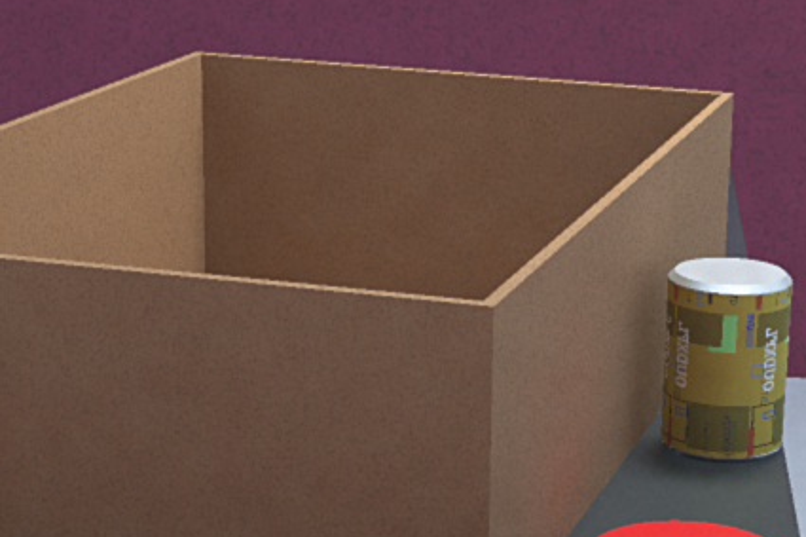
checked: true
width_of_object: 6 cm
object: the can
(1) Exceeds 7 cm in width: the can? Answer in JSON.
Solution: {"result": false}
